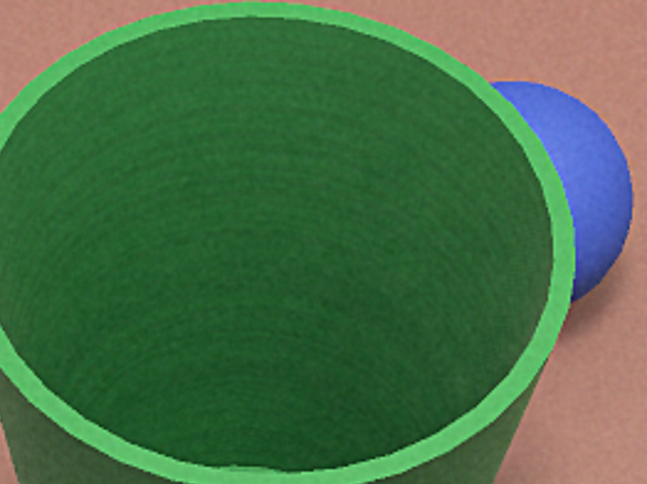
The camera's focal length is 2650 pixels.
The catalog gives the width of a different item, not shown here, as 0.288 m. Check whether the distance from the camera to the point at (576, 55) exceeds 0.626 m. no
